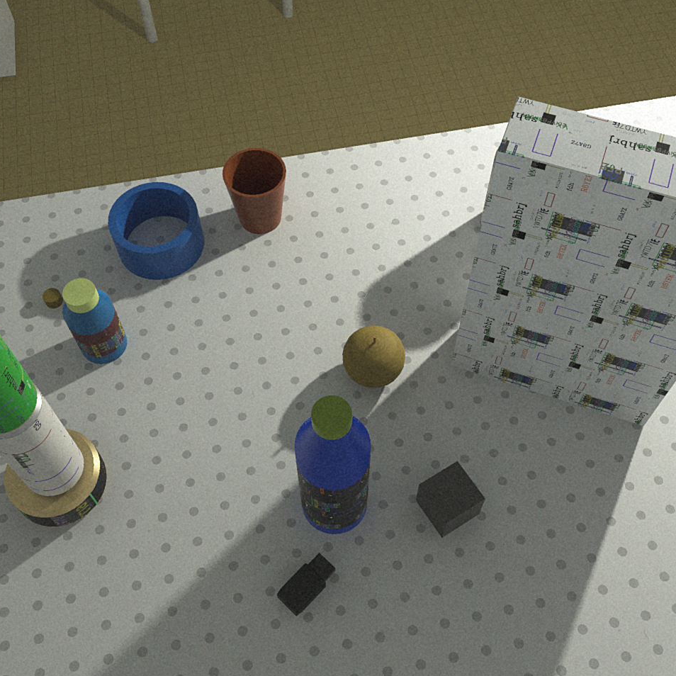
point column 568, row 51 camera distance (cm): 236.4
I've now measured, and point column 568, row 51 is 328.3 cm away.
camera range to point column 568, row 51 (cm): 328.3
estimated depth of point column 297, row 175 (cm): 138.8
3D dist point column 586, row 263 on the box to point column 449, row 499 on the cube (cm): 33
